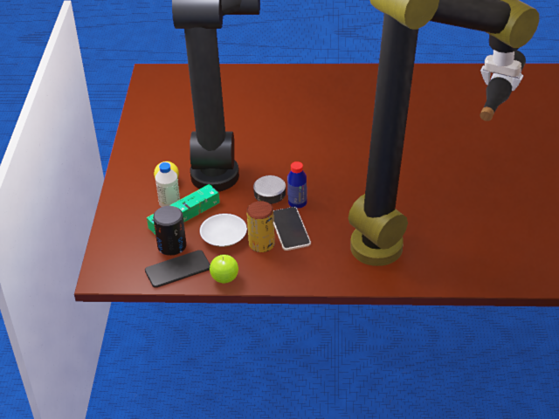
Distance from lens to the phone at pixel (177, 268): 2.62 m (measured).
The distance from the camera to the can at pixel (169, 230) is 2.6 m.
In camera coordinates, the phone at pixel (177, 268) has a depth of 2.62 m.
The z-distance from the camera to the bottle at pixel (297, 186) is 2.74 m.
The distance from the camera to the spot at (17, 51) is 5.14 m.
